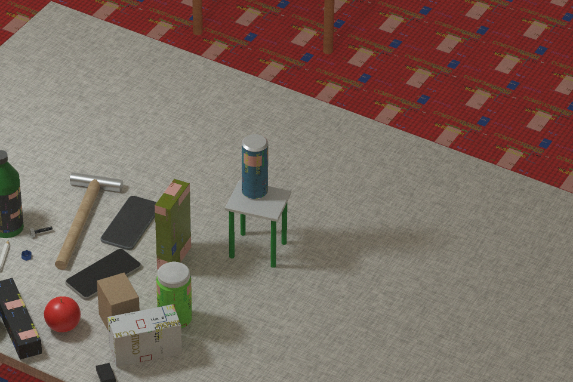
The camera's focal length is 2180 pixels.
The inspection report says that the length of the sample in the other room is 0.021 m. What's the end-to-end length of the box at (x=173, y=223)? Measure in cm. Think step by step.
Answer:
Depth ≈ 438.9 cm
Edge pixels: (171, 181), (173, 261)
Size in pixels = √((173 - 171)² + (261 - 181)²) = 80 px
Real size = depth × size in pixels / focal length = 438.9 × 80 / 2180 = 16.1 cm
